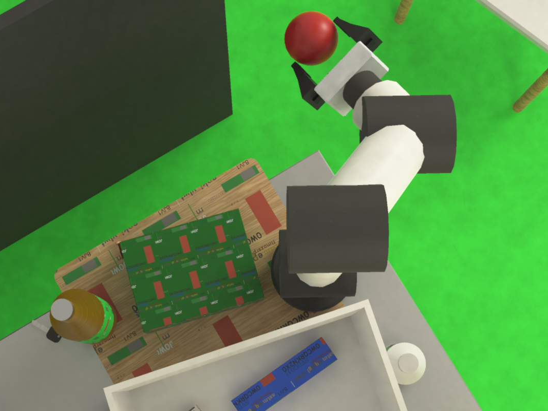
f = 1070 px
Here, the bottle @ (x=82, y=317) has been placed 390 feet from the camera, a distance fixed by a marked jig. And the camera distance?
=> That 390 feet doesn't fit this picture. I'd estimate 5 feet.
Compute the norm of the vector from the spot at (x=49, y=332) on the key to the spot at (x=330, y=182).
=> 2.2 feet or so.
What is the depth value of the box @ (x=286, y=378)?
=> Somewhere near 5.6 feet.
